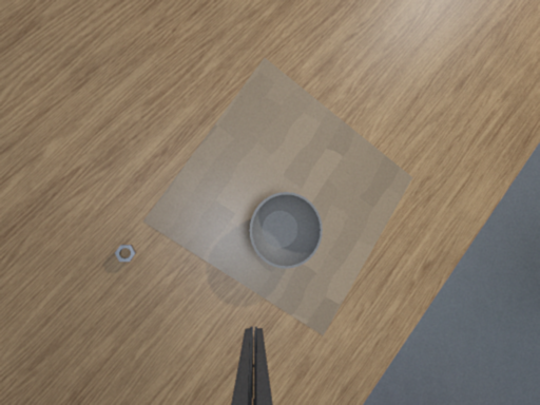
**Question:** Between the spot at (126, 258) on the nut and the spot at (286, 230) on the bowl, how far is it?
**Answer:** 20.3 centimetres.

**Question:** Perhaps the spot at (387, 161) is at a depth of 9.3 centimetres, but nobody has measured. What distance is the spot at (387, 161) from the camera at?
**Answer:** 46.9 centimetres.

